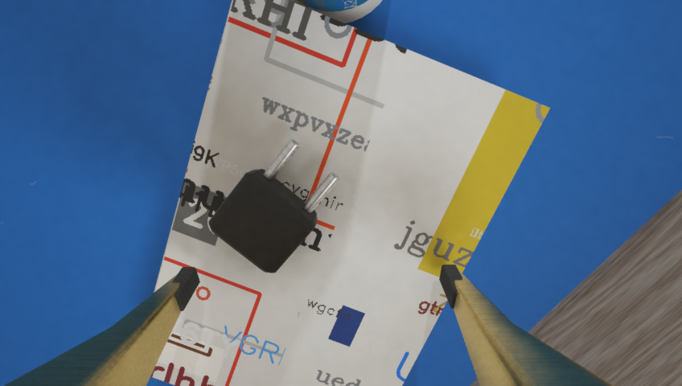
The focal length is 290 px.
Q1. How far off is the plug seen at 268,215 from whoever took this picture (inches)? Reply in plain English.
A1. The camera sees the plug seen at 268,215 at a depth of 4.1 inches.

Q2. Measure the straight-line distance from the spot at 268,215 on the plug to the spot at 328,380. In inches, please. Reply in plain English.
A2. Between the spot at 268,215 on the plug and the spot at 328,380, the distance is 3.6 inches.

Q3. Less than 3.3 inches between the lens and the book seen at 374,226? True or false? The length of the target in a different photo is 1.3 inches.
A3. False

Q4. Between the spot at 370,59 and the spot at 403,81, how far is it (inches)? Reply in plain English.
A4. The direct distance between the spot at 403,81 and the spot at 370,59 works out to 0.6 inches.

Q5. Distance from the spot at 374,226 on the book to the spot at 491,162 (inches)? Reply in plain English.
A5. Taking depth into account, the spot at 374,226 on the book and the spot at 491,162 are 2.1 inches apart.

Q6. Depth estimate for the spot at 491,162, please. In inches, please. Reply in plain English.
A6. The distance between the lens and the spot at 491,162 is 4.5 inches.

